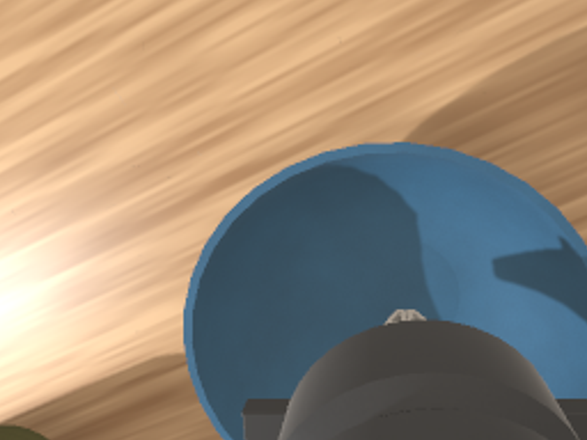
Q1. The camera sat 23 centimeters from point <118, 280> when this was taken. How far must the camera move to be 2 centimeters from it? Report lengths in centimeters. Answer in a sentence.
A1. It works out to 21 centimeters.

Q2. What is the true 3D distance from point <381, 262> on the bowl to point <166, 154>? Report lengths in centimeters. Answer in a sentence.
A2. Point <381, 262> on the bowl and point <166, 154> are 10 centimeters apart.

